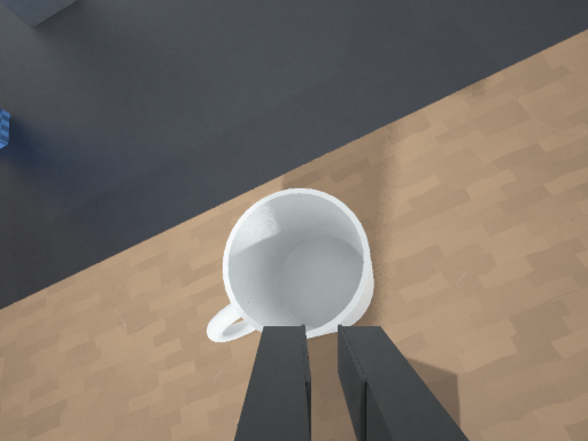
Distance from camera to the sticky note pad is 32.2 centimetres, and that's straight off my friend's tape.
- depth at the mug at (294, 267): 24.9 centimetres
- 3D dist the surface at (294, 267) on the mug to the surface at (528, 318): 16.8 centimetres
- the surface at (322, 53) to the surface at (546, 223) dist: 113.7 centimetres
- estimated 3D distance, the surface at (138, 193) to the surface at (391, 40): 111.9 centimetres
